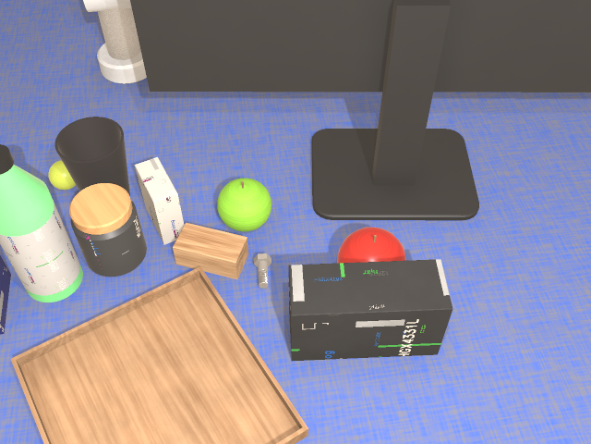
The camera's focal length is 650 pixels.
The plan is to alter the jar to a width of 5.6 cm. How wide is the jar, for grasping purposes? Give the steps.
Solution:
Depth ≈ 75.0 cm
Endpoints: (78, 239), (138, 219)
Span in the image = sqrt((138 - 78)^2 + (239 - 219)^2) = 63 px
Actual span = depth * span in the image / focal length = 75.0 * 63 / 650 = 7.3 cm
